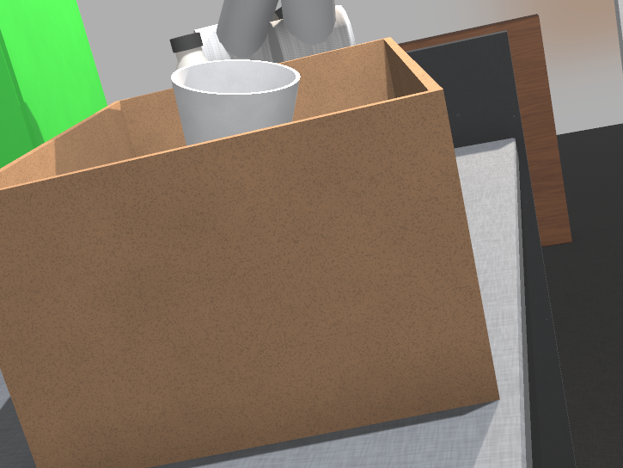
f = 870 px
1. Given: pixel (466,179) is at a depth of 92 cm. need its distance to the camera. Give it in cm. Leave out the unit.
92
